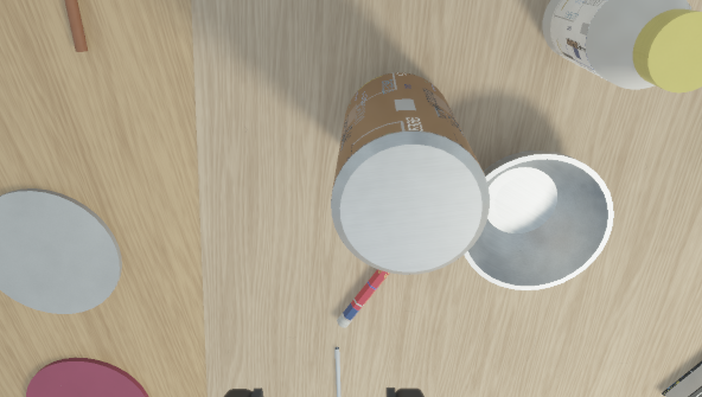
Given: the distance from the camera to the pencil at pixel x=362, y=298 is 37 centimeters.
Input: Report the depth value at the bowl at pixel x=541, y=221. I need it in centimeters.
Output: 34 centimeters from the camera.
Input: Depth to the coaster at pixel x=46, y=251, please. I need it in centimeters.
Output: Depth: 37 centimeters.
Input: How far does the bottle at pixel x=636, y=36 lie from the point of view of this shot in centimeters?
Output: The depth is 21 centimeters.
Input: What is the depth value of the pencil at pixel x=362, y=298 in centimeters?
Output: I'll go with the given 37 centimeters.
